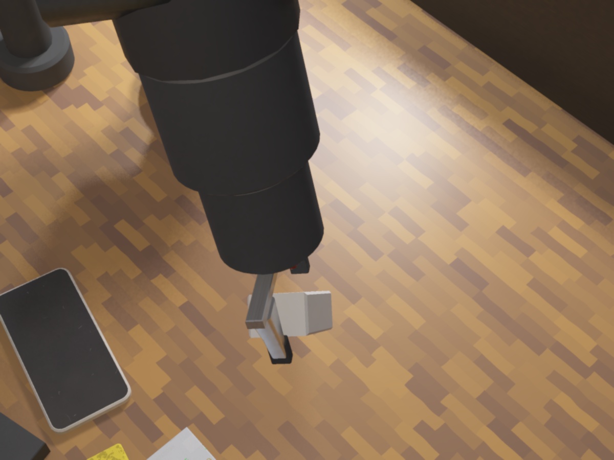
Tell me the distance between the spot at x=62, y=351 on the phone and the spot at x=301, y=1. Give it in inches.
~18.9 inches
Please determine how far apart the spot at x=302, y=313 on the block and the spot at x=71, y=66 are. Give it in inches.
~23.2 inches
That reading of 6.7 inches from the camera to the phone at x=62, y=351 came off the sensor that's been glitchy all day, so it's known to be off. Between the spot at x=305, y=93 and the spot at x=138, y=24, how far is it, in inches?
~3.3 inches
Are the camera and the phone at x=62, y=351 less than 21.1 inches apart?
no
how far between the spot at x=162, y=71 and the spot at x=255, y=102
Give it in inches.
~1.6 inches
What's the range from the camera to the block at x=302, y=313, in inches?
~19.3 inches
